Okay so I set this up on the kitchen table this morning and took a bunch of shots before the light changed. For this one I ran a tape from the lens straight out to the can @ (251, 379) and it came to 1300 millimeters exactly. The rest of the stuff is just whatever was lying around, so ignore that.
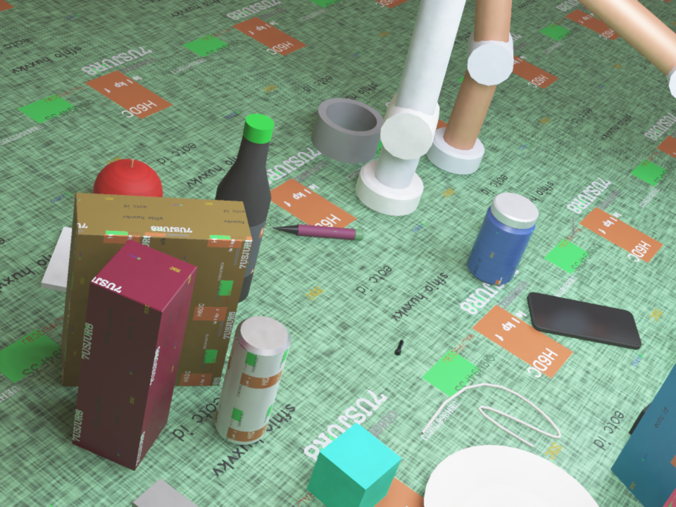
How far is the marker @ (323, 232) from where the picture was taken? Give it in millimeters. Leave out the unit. 1766
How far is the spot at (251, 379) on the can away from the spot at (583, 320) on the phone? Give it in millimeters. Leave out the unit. 697
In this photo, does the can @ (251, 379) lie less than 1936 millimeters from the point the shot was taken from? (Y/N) Y
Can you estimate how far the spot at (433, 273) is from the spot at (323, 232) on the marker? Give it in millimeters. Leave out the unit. 203
